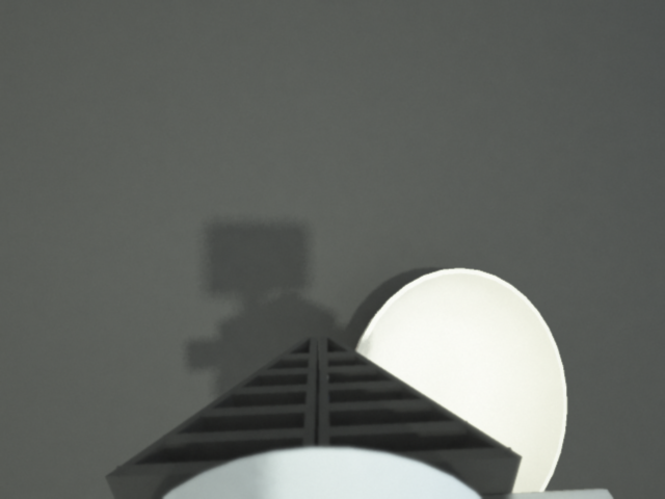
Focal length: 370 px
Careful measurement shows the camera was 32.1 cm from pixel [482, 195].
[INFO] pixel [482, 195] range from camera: 32.1 cm
